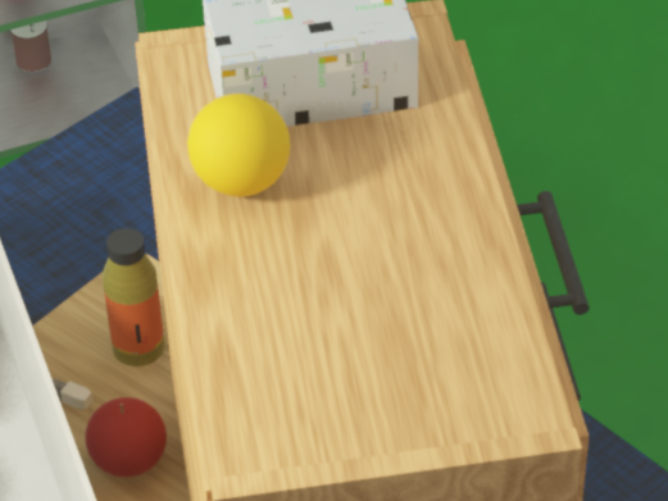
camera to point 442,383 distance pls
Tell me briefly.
Relative to the camera, point 442,383 sits at a depth of 134 cm.

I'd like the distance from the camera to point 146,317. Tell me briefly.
The range from the camera to point 146,317 is 183 cm.

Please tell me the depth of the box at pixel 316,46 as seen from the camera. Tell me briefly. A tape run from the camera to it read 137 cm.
Measured from the camera, the box at pixel 316,46 is 137 cm away.

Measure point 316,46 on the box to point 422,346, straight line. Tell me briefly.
The direct distance between point 316,46 on the box and point 422,346 works out to 22 cm.

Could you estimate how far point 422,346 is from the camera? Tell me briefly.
The camera sees point 422,346 at a depth of 127 cm.

